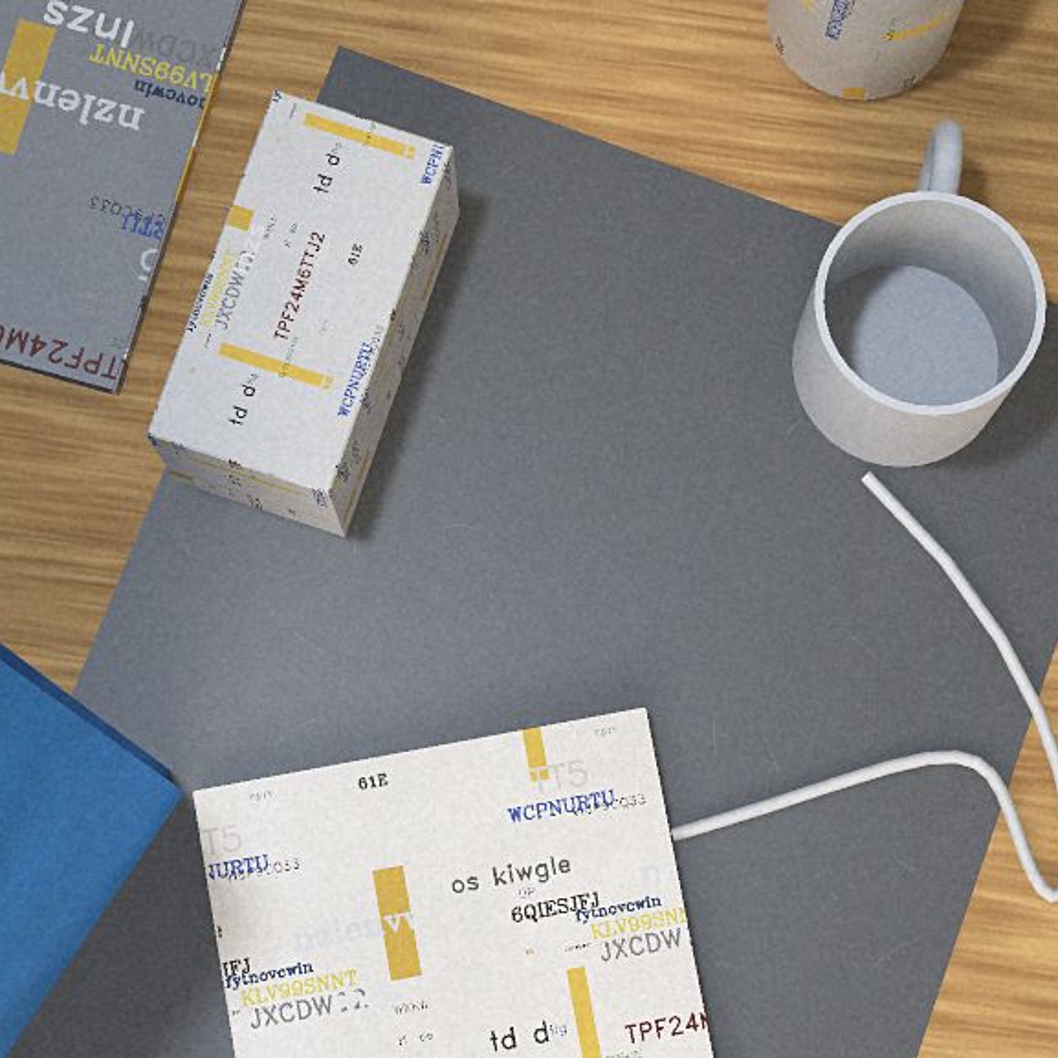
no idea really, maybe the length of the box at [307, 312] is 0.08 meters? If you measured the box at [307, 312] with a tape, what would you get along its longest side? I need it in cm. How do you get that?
Depth ≈ 88.0 cm
Edge pixels: (239, 501), (374, 121)
Apparent span = √((374 − 239)² + (501 − 121)²) = 403 px
Focal length ≈ 2610 px
Physical span = depth × apparent span ÷ focal length = 88.0 × 403 ÷ 2610 = 13.6 cm
